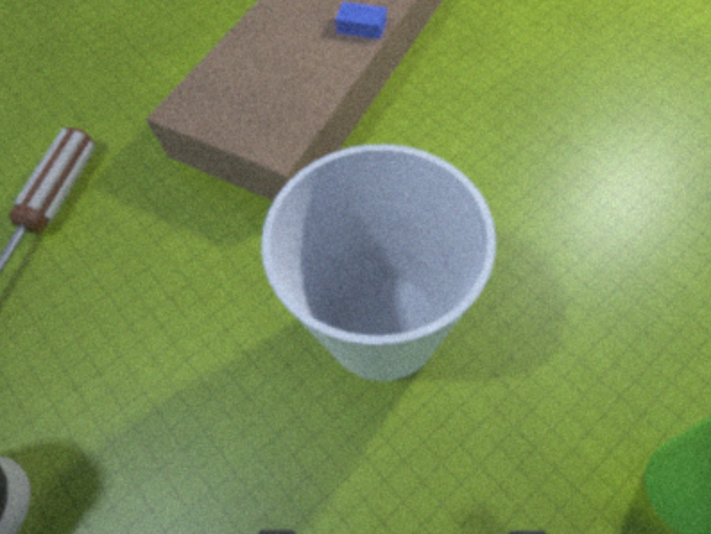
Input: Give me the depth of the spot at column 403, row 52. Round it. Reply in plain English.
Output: Approximately 38 cm.
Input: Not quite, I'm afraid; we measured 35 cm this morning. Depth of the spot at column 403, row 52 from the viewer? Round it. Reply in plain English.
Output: 35 cm, going by the figure you gave.
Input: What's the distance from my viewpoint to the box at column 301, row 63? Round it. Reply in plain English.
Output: Depth: 31 cm.
